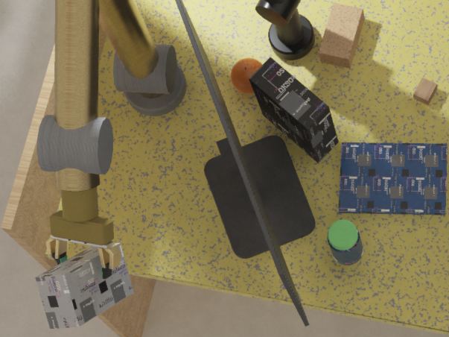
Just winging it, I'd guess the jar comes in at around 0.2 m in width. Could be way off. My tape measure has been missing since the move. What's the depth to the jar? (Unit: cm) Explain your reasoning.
Real size ≈ 5.9 cm
Edges: (329, 247), (360, 237)
Size in the image = √((360 − 329)² + (247 − 237)²) = 33 px
Focal length ≈ 1460 px
Distance from the camera = focal length × real size ÷ size in the image = 1460 × 5.9 ÷ 33 = 261.0 cm
